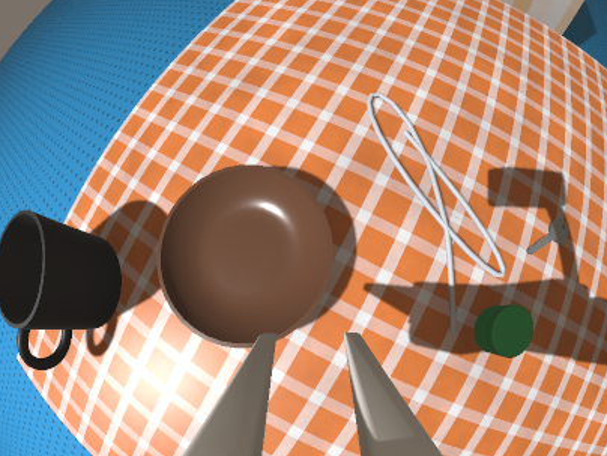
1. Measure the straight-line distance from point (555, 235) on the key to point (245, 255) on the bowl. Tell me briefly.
0.24 m or so.
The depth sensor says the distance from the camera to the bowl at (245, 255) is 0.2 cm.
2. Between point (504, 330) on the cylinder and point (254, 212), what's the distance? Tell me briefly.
Estimated: 0.182 m.
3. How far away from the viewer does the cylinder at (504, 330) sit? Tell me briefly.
I'd say 0.144 m.
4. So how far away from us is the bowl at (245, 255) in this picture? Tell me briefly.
It looks closer to 0.197 m, so I'd double-check that 0.2 cm.
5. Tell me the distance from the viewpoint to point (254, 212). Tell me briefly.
0.204 m or so.
